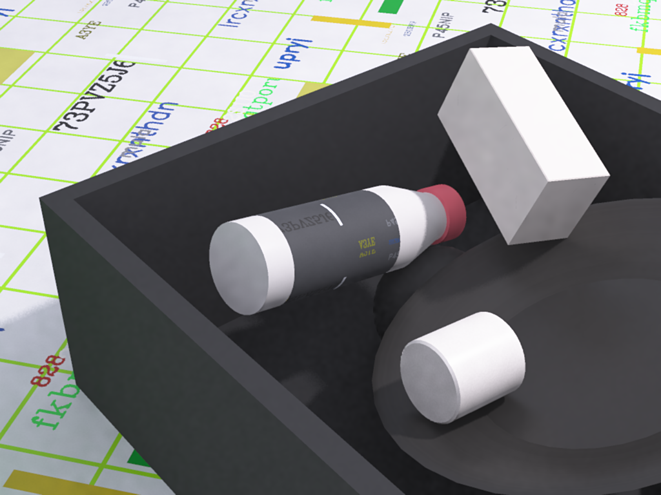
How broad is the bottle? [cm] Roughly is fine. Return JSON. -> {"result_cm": 4}
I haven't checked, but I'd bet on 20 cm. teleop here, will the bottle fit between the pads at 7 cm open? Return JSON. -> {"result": true}
